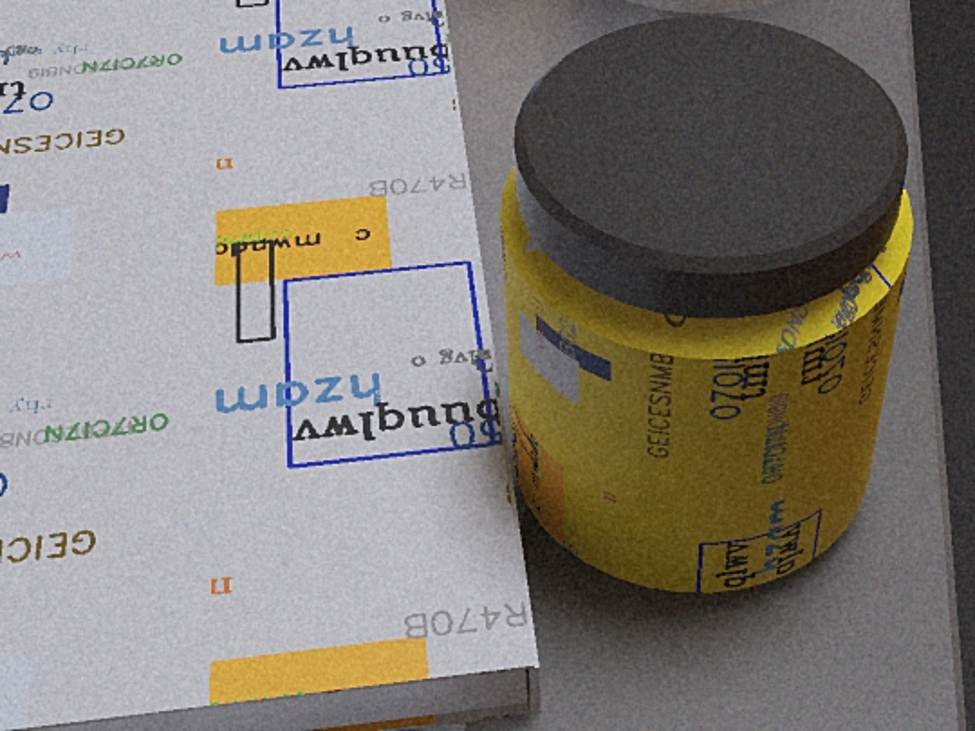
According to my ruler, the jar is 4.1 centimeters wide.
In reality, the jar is 4.1 centimeters wide.
